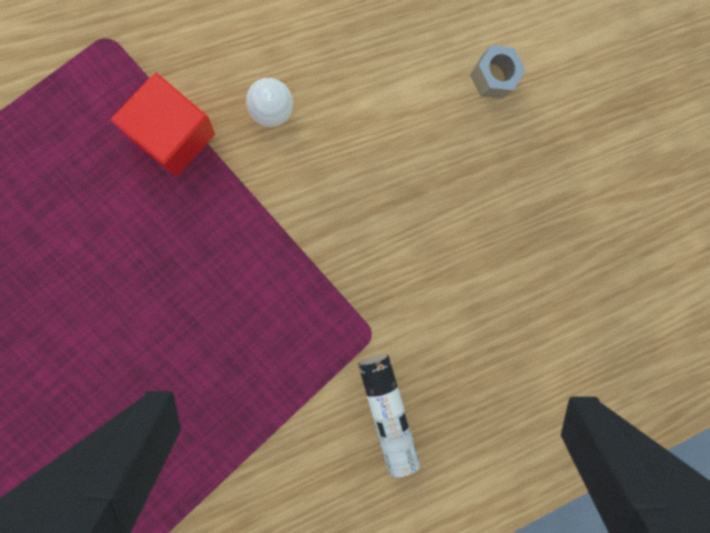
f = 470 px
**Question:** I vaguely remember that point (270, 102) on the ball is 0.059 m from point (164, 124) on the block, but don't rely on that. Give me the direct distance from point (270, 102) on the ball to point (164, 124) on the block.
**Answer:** ~0.054 m.

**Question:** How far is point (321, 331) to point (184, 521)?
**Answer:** ~0.125 m.

